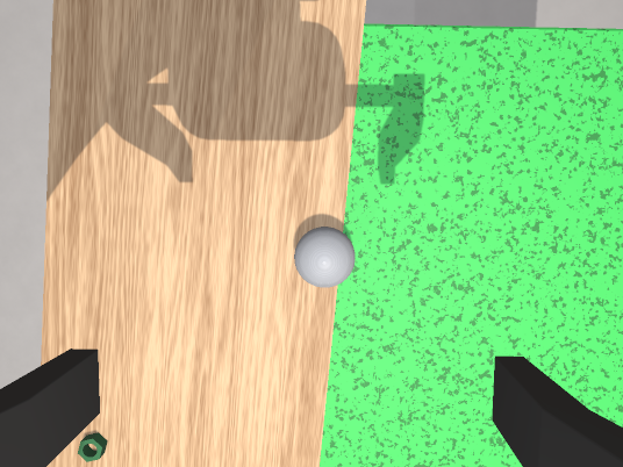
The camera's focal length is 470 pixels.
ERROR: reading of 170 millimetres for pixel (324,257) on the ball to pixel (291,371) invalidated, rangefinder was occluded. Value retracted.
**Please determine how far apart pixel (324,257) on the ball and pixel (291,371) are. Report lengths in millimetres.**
101 millimetres

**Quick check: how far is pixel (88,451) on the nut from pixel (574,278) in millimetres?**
368 millimetres

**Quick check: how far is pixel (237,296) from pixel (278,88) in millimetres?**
146 millimetres

